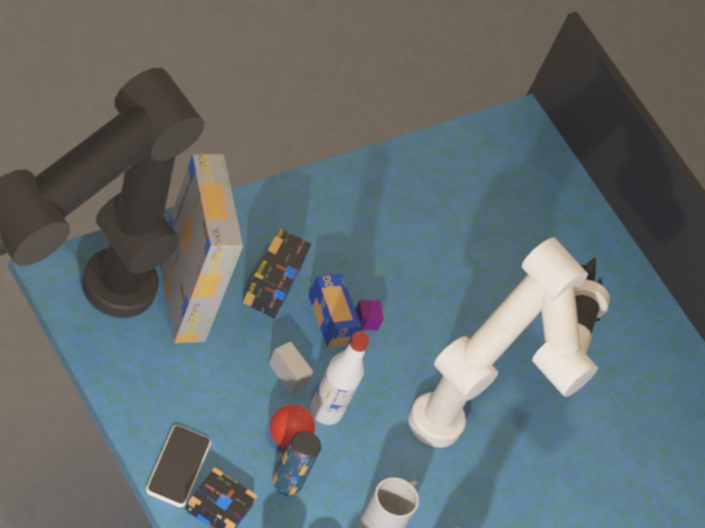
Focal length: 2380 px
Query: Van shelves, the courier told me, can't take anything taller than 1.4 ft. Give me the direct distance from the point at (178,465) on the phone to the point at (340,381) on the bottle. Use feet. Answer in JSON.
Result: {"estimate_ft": 1}
